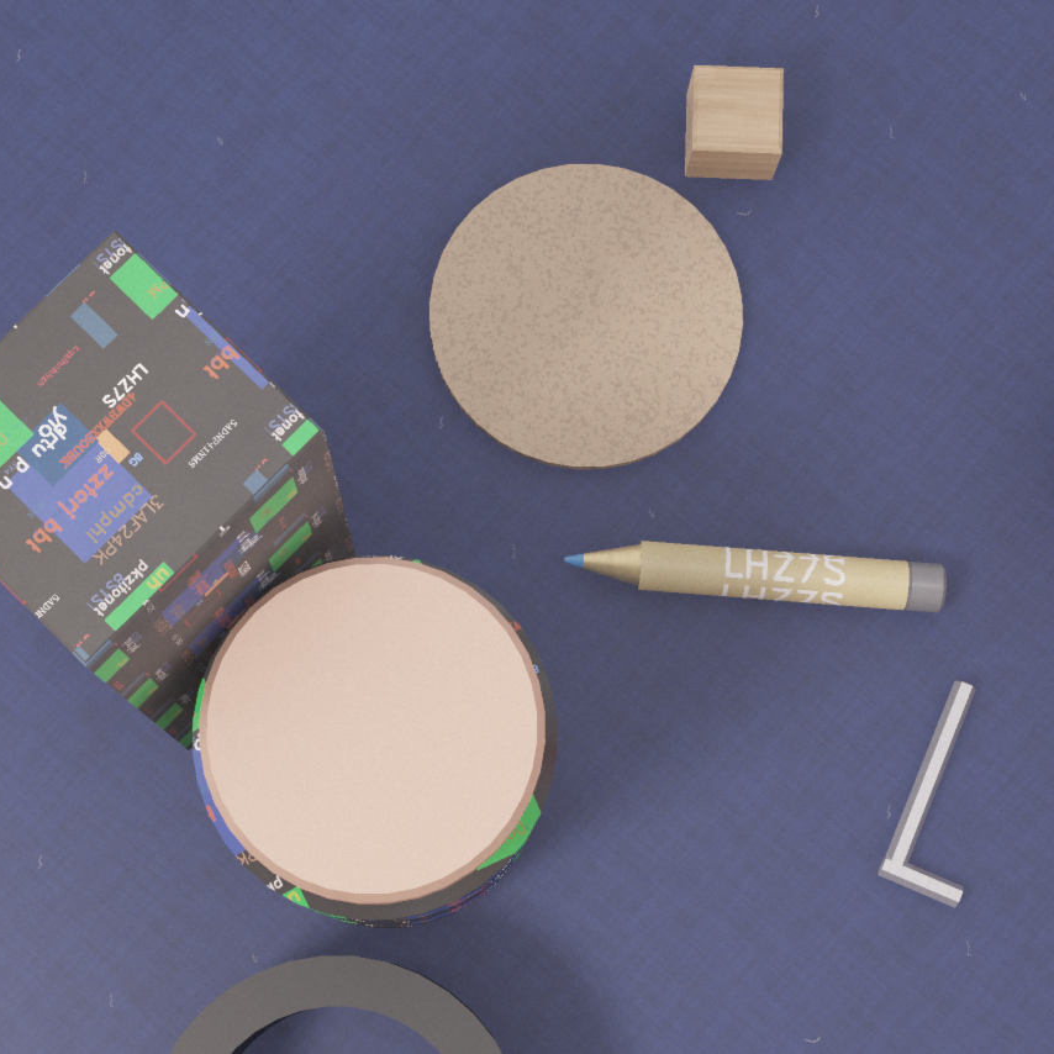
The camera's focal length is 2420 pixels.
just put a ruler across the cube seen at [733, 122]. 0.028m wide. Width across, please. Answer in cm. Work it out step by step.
Actual size = 2.8 cm (from the question)
Answer: 2.8 cm
